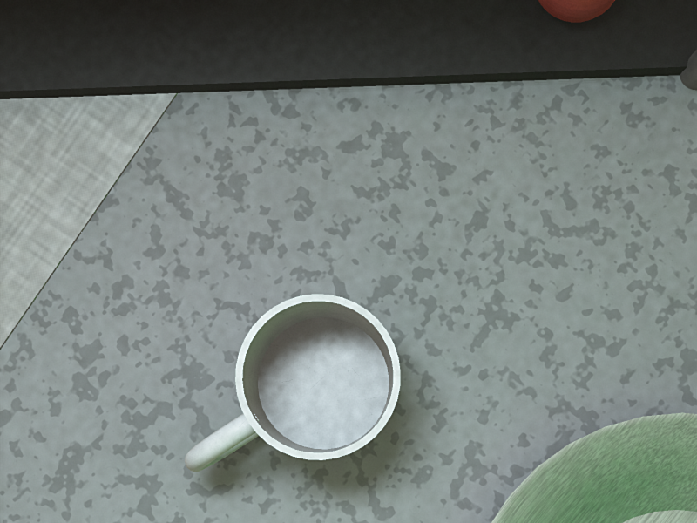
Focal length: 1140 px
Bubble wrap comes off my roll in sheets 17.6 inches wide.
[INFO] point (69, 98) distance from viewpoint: 22.9 inches.
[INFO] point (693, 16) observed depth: 22.5 inches.
